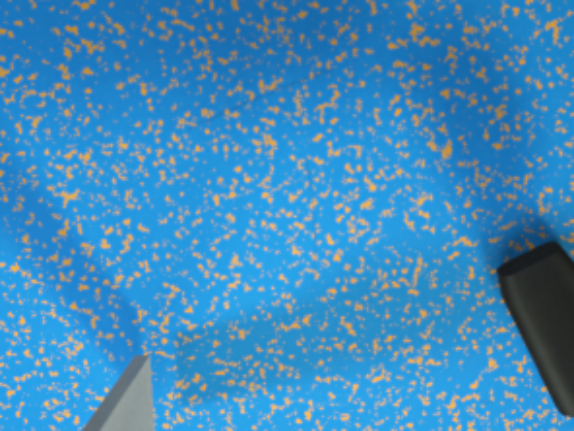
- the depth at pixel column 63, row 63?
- 12.5 cm
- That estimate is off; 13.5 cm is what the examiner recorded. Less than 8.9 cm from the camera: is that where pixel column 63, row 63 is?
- no
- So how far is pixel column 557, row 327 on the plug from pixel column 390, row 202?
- 5 cm
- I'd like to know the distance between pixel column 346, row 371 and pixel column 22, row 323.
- 8.2 cm
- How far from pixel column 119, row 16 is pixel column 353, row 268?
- 8 cm
